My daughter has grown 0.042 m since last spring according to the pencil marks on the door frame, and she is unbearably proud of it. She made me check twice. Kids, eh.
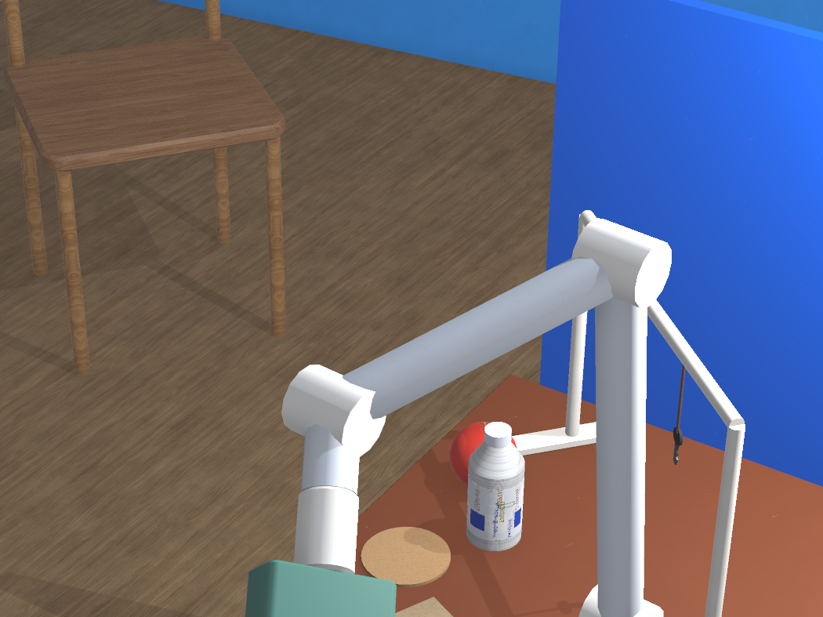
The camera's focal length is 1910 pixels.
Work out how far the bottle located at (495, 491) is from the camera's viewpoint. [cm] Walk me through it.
Physical size ≈ 6.1 cm
Edges: (468, 485), (523, 487)
Apparent size = √((523 - 468)² + (487 - 485)²) = 55 px
Depth = focal length · physical size / apparent size = 1910 · 6.1 / 55 = 211.8 cm
